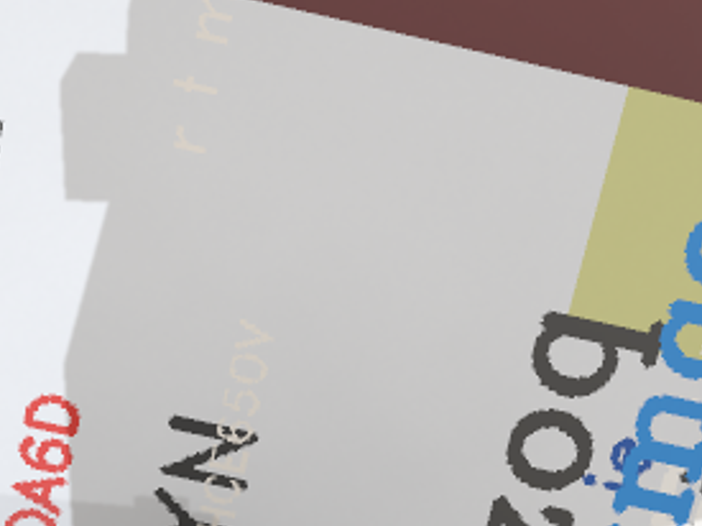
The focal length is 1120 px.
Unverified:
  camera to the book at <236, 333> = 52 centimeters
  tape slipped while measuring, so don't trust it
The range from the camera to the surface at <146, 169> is 11.1 centimeters.
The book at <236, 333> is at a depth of 11.5 centimeters.
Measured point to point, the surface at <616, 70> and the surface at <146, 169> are 5.9 centimeters apart.
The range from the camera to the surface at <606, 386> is 11.5 centimeters.
